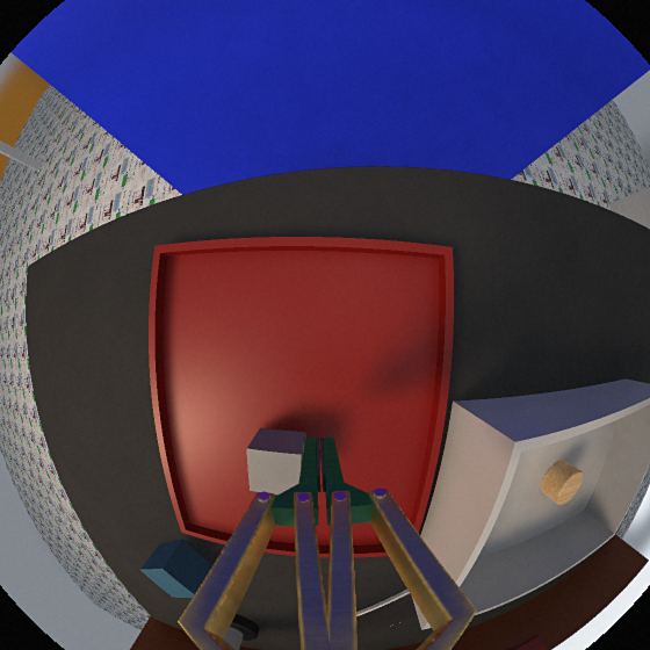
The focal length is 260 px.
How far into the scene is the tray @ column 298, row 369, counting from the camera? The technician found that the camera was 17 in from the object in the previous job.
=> 6.7 in
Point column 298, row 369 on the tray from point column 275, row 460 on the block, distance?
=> 2.4 in
